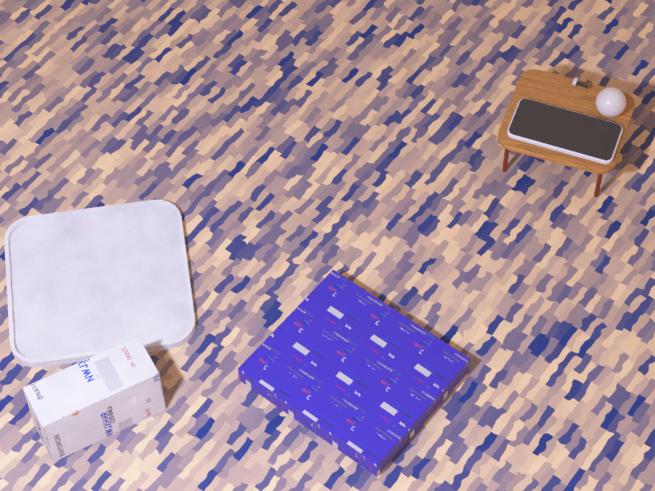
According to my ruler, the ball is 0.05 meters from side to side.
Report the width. 0.05 meters
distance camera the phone 2.79 meters
